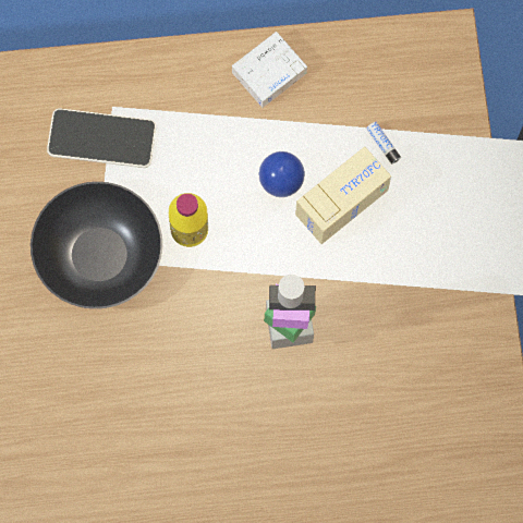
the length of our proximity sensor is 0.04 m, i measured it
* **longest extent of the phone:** 0.15 m
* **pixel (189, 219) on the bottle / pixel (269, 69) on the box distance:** 0.29 m
